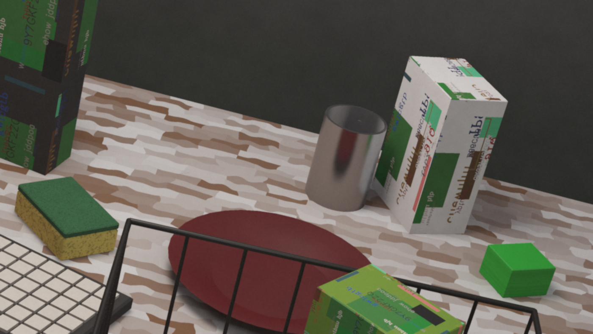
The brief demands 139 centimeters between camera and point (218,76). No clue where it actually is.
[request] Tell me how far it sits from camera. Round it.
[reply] 180 centimeters.
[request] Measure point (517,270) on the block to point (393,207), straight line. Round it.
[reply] 17 centimeters.
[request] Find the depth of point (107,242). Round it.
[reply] 130 centimeters.
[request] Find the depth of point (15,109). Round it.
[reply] 139 centimeters.
